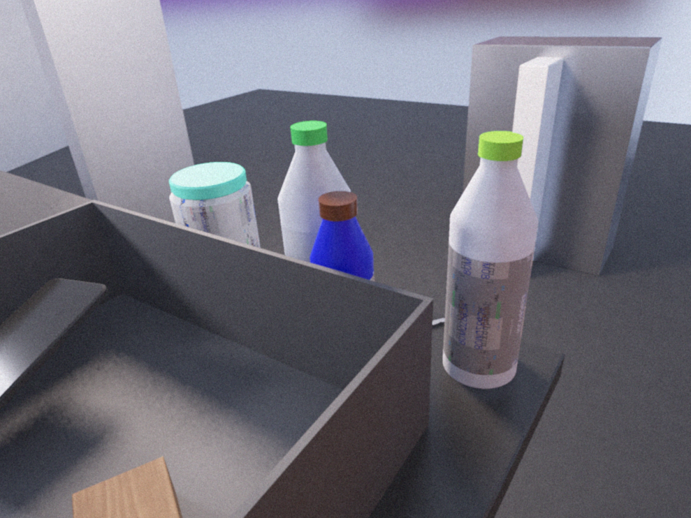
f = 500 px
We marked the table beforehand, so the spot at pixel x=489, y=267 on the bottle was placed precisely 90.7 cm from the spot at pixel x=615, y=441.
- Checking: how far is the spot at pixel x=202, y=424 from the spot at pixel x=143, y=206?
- Around 141.2 cm
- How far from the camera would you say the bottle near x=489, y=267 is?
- Around 26.6 cm
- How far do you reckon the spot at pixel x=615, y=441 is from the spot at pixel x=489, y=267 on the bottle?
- 90.7 cm
